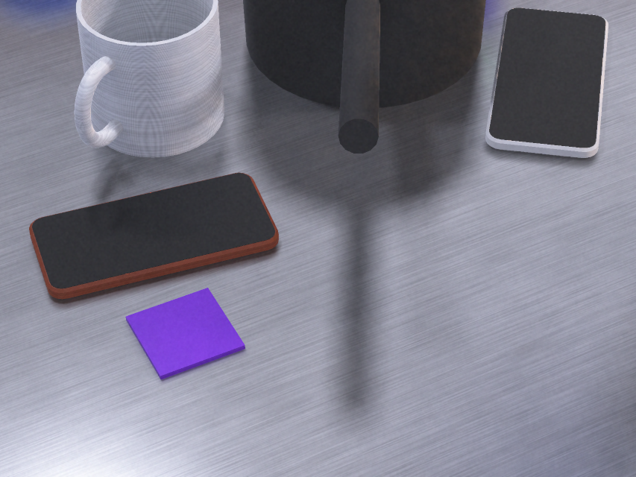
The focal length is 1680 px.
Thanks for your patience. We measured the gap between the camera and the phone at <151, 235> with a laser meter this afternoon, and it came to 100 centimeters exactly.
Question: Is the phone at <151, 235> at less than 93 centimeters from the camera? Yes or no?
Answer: no

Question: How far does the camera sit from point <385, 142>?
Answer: 107 centimeters

